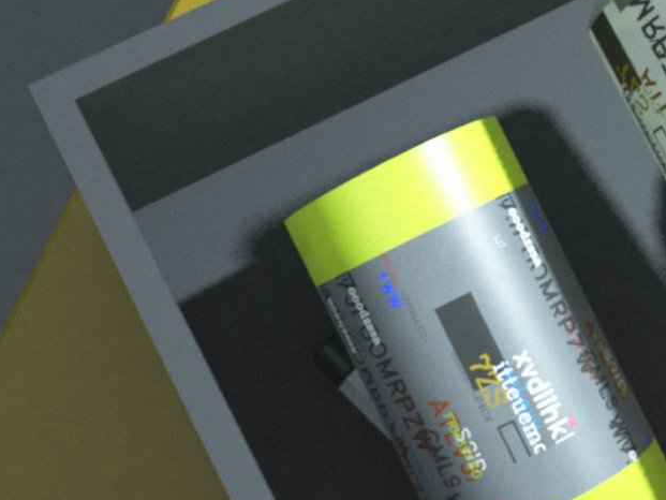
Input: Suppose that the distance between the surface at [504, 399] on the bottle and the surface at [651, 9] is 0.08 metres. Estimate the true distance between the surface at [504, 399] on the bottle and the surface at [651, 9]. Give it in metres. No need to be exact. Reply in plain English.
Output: I get 0.08 metres.
